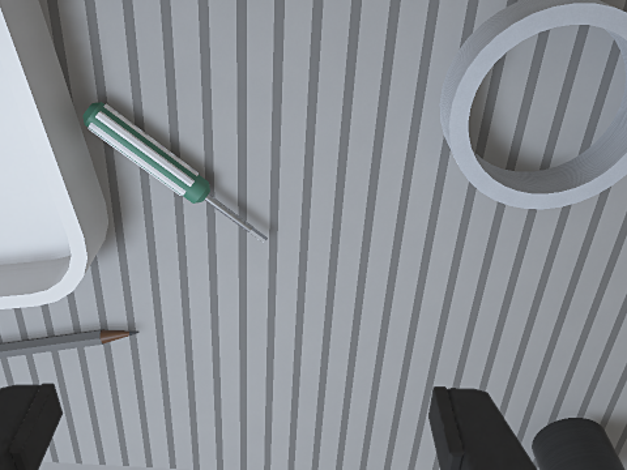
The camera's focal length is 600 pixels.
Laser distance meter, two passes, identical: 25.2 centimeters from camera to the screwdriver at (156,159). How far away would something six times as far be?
151.2 centimeters.
